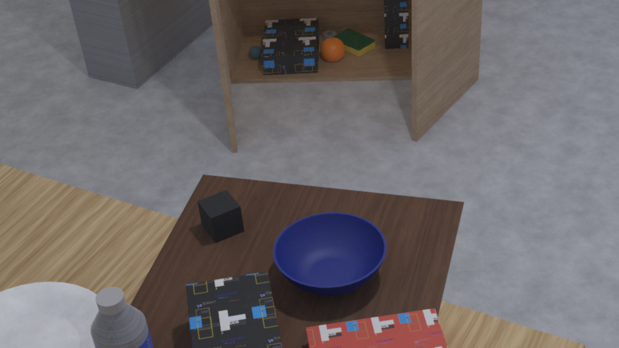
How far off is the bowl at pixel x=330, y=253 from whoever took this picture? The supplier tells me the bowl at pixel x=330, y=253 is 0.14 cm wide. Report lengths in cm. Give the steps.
0.14 cm can't be right, so I'll go by the picture.
True size ≈ 14.2 cm
Edge pixels: (273, 254), (385, 254)
Size in pixels = 385 - 273 = 112 px
Focal length ≈ 970 px
Distance from the camera = focal length · true size / size in pixels = 970 · 14.2 / 112 = 123.0 cm
